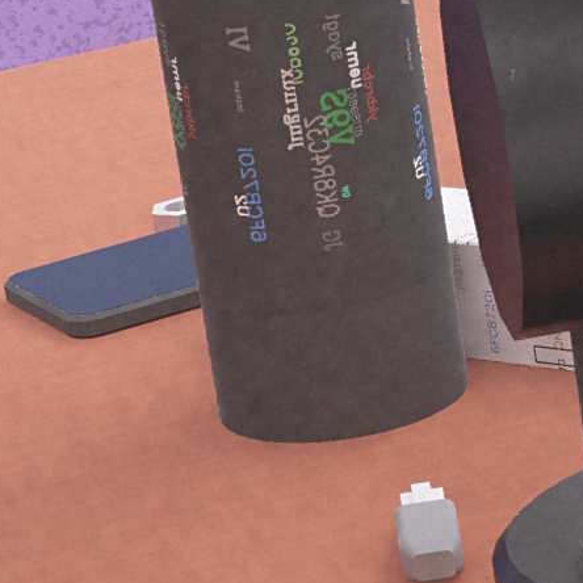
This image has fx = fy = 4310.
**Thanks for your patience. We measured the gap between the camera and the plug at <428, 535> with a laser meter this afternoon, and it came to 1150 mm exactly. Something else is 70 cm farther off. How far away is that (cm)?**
185 cm

